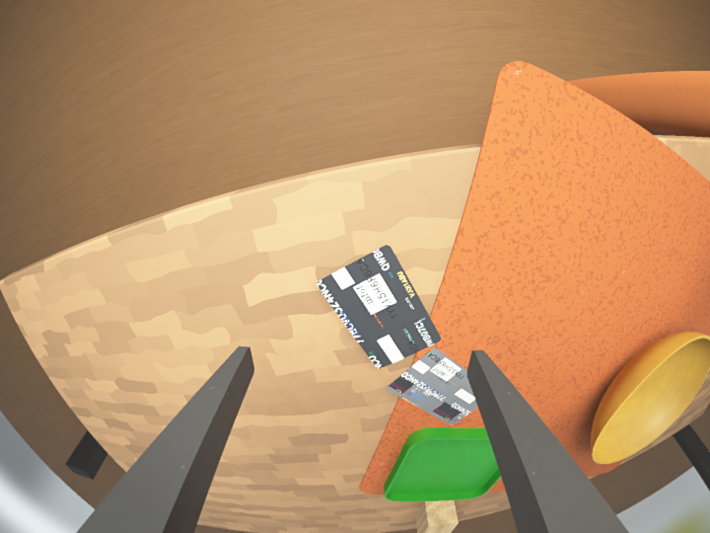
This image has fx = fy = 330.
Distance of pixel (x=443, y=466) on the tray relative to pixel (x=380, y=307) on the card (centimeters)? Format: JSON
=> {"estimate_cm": 22}
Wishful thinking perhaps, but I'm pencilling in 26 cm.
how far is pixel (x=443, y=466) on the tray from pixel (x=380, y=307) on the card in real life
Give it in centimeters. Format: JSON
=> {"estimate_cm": 22}
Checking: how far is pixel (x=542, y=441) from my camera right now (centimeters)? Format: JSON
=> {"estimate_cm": 8}
